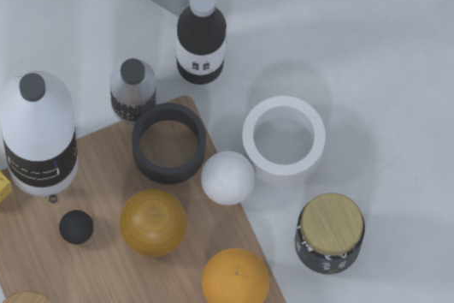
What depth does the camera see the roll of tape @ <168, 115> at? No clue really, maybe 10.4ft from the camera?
11ft, roughly.

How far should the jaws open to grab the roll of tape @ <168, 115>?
That'd be about 0.3ft.

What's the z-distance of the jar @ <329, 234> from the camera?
Roughly 10.6ft from the viewpoint.

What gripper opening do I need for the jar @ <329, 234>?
It measures about 0.3ft.

